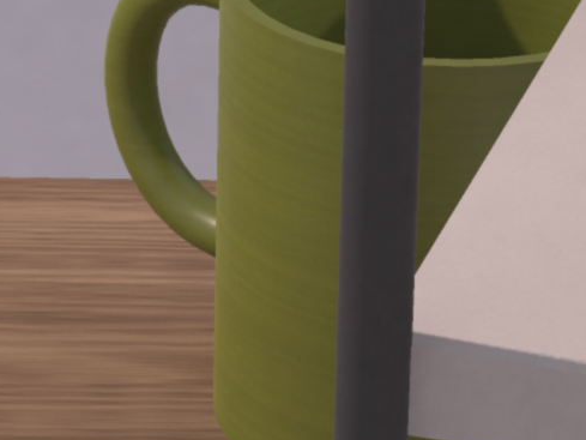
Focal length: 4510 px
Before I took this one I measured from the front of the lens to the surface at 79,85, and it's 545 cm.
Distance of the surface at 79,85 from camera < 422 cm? Nope
